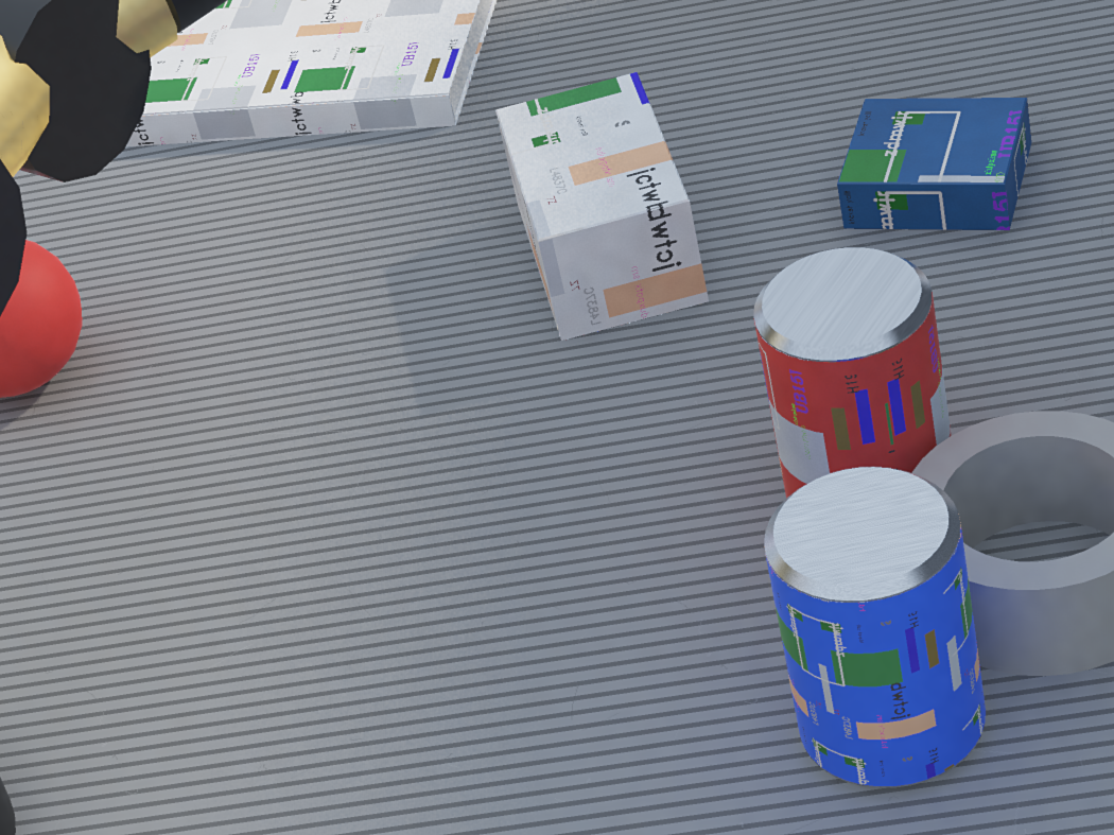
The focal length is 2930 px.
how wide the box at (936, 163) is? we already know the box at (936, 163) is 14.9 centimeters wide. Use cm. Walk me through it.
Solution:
Actual span = 14.9 cm (from the question)
There's nothing to calculate: the width is 14.9 cm.
